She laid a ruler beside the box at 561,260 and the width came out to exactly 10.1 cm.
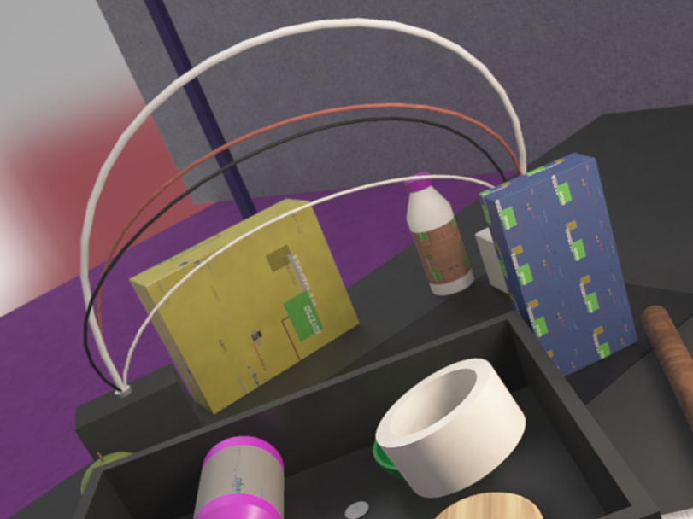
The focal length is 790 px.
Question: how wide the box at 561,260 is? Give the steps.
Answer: Physical span = 10.1 cm (from the question)
There's nothing to calculate: the width is 10.1 cm.
